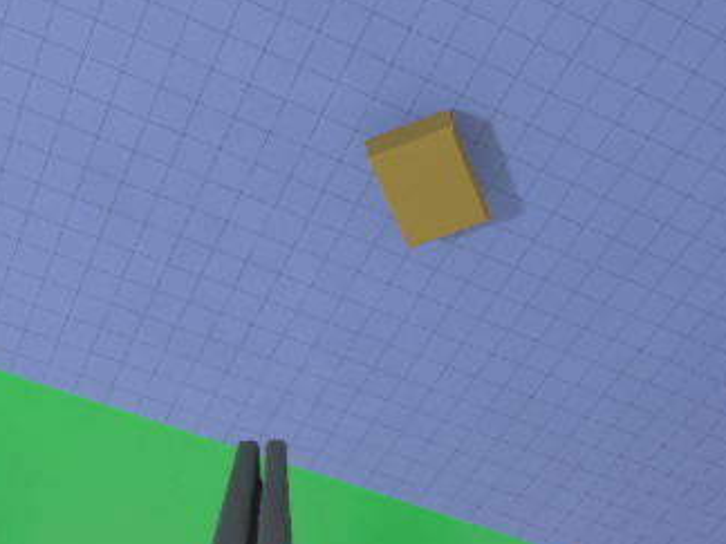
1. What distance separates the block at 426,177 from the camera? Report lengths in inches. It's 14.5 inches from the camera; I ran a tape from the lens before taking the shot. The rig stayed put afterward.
14.5 inches
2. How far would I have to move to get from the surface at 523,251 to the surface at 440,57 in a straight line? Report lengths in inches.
4 inches
